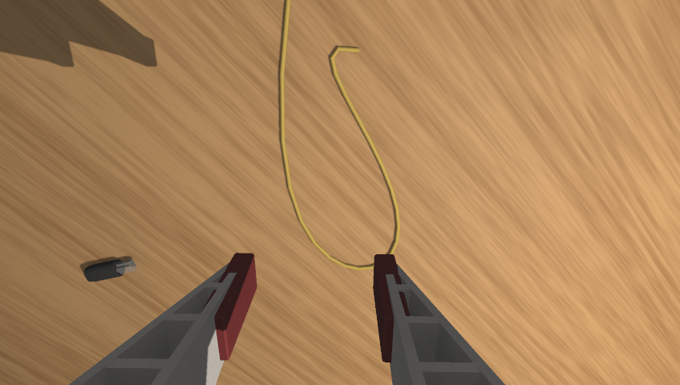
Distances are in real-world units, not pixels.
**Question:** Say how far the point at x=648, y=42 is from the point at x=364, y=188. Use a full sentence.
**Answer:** The point at x=648, y=42 and the point at x=364, y=188 are 26.6 cm apart.

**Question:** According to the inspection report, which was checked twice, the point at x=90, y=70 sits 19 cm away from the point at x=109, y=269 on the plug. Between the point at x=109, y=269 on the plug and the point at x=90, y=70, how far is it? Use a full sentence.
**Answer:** The straight-line distance between the point at x=109, y=269 on the plug and the point at x=90, y=70 is 19 cm.

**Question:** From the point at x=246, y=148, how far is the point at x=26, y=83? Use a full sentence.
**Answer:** In the real scene, the point at x=246, y=148 and the point at x=26, y=83 are separated by 18.9 cm, point to point.

